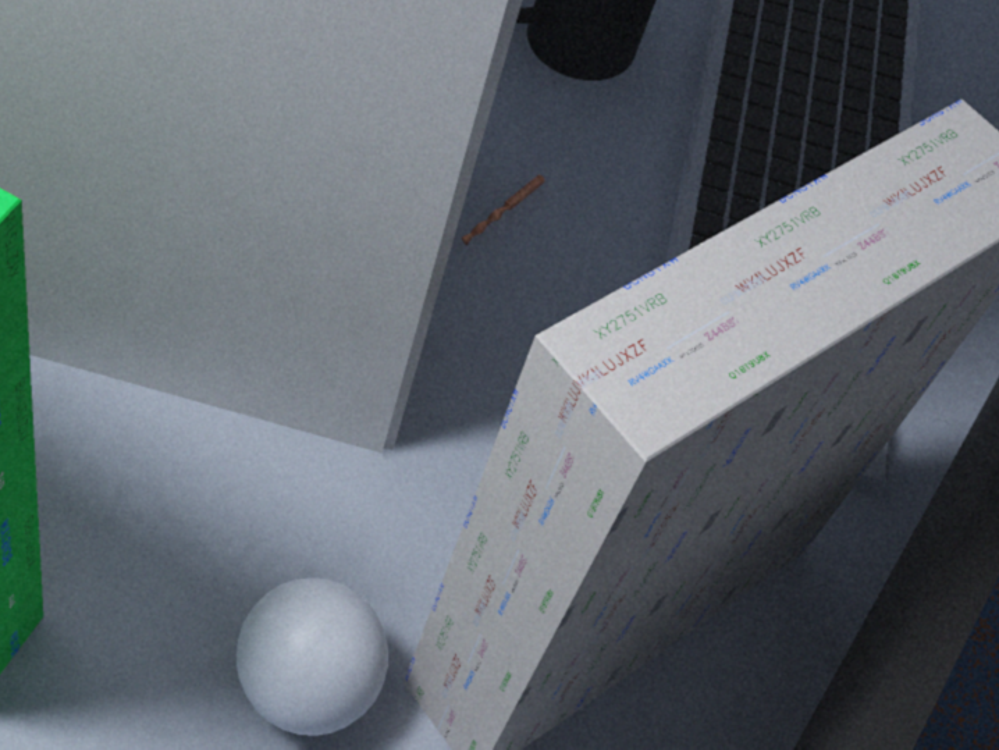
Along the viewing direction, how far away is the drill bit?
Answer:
approx. 92.3 centimetres
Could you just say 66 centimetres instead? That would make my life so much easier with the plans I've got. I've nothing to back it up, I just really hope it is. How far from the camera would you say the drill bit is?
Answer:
approx. 92.3 centimetres
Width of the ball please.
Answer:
approx. 6.5 centimetres
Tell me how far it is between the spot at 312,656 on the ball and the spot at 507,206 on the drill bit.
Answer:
approx. 32.5 centimetres
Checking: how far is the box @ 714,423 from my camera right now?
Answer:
approx. 51.6 centimetres
